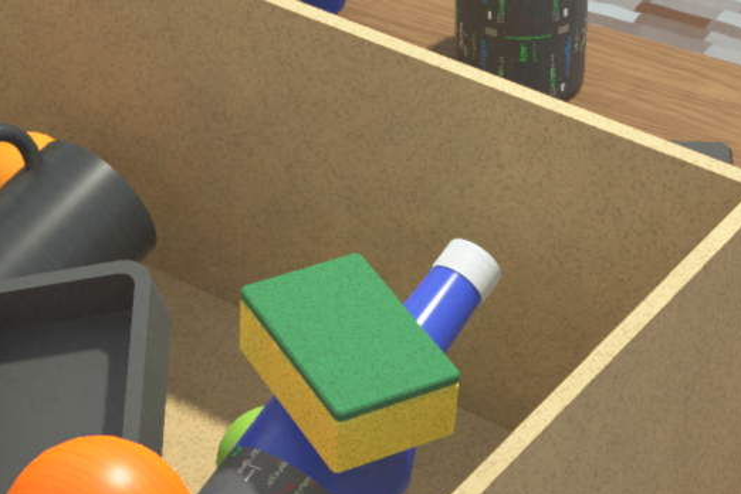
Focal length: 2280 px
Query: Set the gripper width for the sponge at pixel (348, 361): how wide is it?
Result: 6.9 cm.
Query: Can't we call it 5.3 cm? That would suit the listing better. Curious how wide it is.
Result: 6.9 cm.
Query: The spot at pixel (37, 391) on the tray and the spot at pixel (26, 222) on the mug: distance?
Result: 10.9 cm.
